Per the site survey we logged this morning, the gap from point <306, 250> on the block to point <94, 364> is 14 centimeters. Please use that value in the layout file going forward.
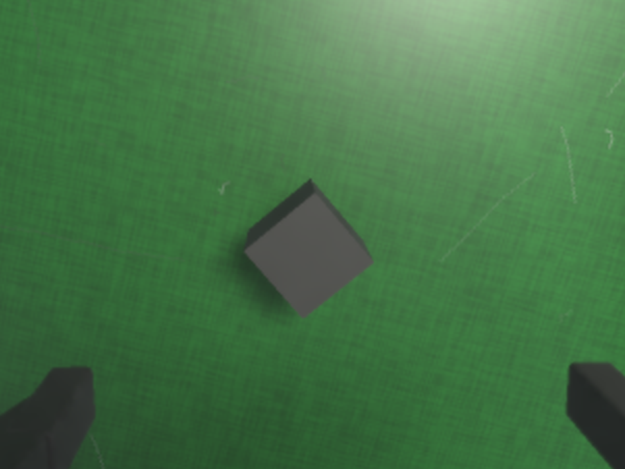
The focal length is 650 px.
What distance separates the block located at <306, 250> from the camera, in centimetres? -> 29.6
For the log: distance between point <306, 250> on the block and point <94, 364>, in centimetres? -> 14
